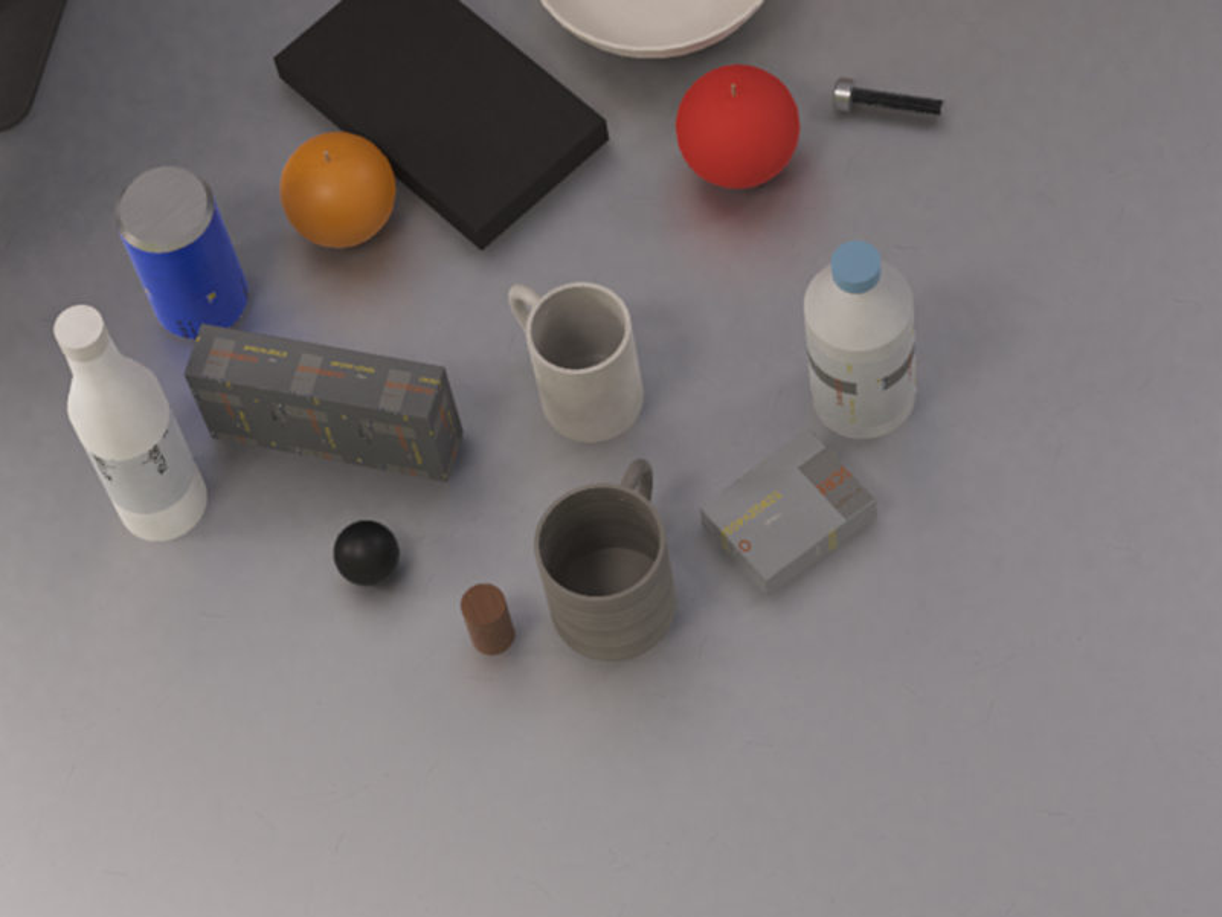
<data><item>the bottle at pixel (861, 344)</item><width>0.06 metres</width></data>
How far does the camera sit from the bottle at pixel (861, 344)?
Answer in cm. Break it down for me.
True span ≈ 6.0 cm, as given
Edge pixels: (807, 342), (912, 338)
Apparent span = sqrt((912 - 807)^2 + (342 - 338)^2) = 105 px
Focal length ≈ 3260 px
Distance from the camera = focal length * true span / apparent span = 3260 * 6.0 / 105 = 186.3 cm
